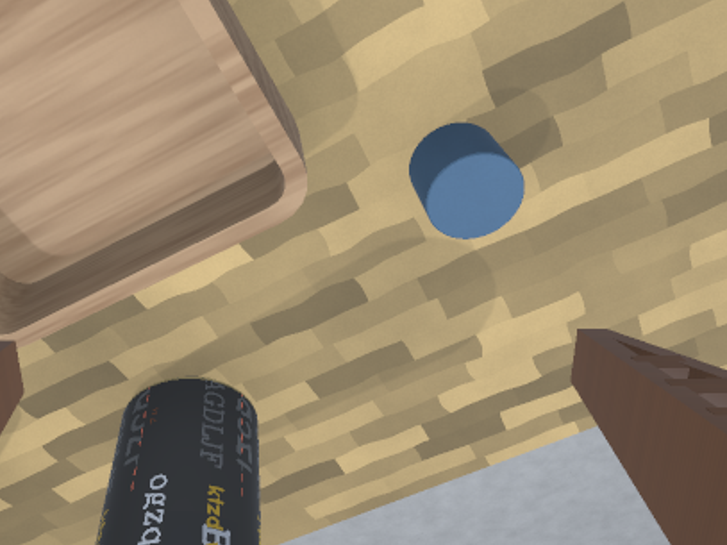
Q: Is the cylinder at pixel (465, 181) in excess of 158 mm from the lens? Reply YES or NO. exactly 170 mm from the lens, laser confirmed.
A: YES
